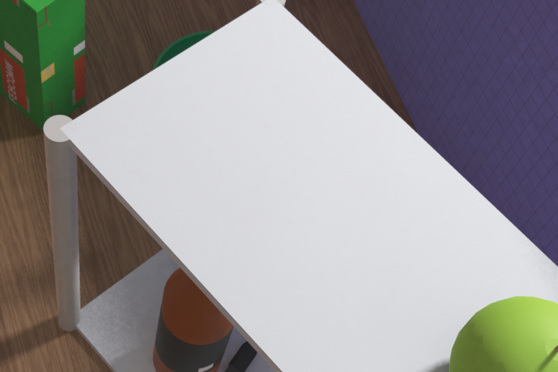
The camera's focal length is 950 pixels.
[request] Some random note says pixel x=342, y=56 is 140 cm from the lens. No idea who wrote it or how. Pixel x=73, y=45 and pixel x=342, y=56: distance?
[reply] 31.7 cm
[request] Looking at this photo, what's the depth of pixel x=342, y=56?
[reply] 105.3 cm
